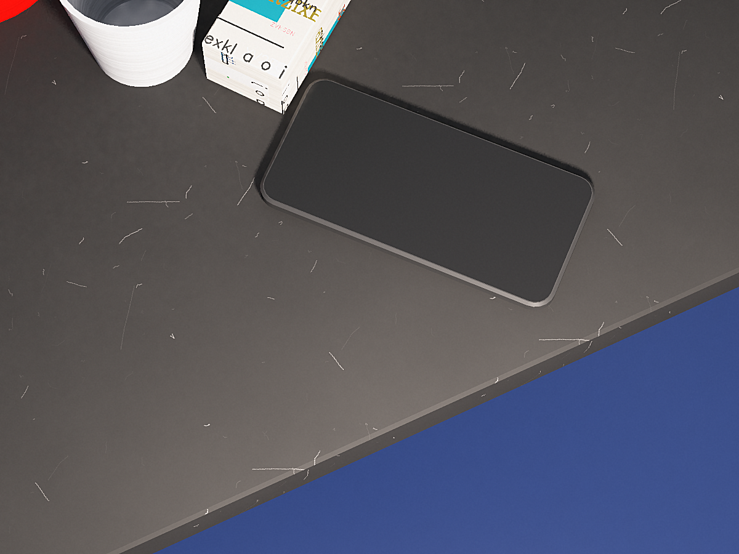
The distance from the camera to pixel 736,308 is 176.1 centimeters.
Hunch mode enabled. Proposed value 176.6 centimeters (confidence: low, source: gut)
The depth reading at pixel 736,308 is 176.1 centimeters.
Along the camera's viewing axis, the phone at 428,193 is 97.9 centimeters out.
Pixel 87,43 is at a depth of 97.4 centimeters.
